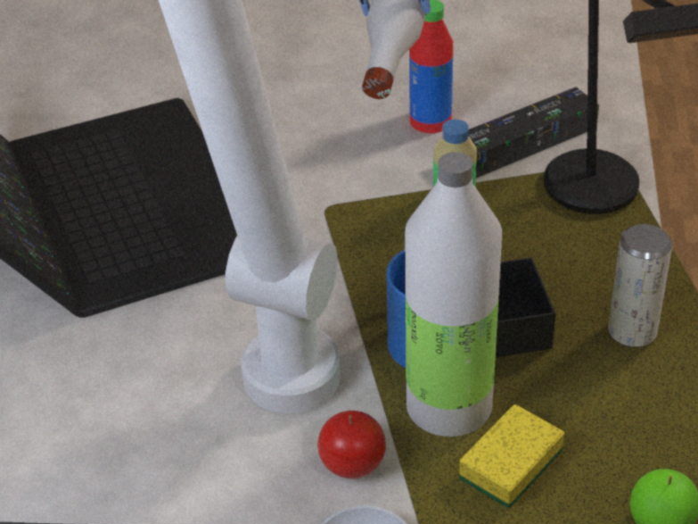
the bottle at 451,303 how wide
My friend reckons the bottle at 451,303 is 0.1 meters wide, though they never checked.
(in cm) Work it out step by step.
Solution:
Depth: about 124.9 cm
Edge pixels: (406, 294), (497, 294)
Apparent span = 497 - 406 = 91 px
Focal length: about 1350 px
Actual span = depth * apparent span / focal length = 124.9 * 91 / 1350 = 8.4 cm
